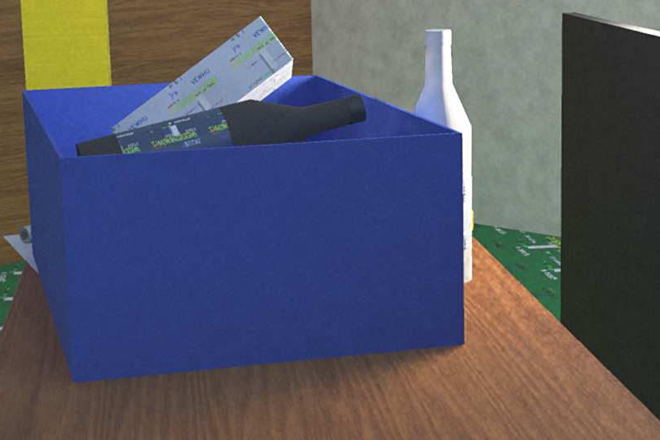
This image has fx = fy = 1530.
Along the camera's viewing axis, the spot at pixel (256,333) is 152 centimeters out.
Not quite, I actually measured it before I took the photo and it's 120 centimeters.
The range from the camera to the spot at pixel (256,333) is 120 centimeters.
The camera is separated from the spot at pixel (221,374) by 118 centimeters.
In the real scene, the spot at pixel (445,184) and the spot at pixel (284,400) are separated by 23 centimeters, point to point.
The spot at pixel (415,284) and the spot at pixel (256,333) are 13 centimeters apart.
